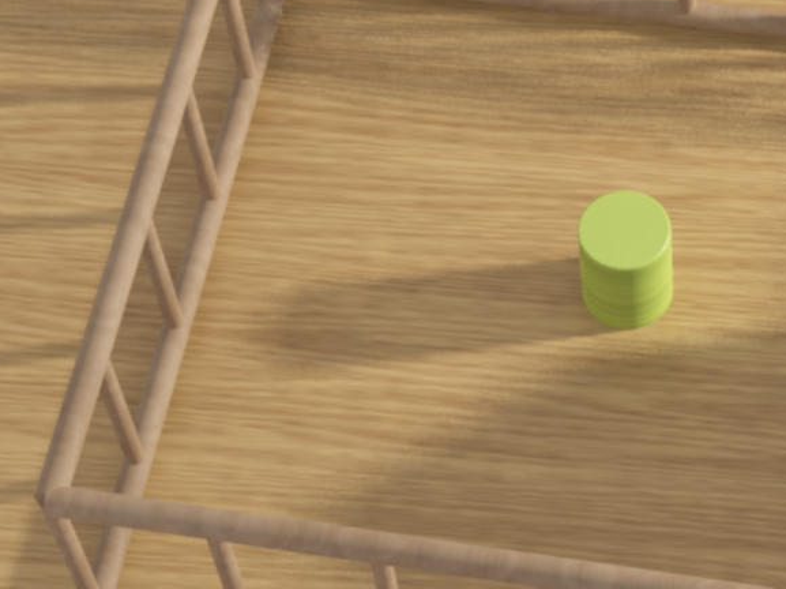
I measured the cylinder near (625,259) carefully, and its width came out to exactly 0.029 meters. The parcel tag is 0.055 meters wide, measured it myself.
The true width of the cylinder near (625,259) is 0.029 meters.
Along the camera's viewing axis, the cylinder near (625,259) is 0.923 meters out.
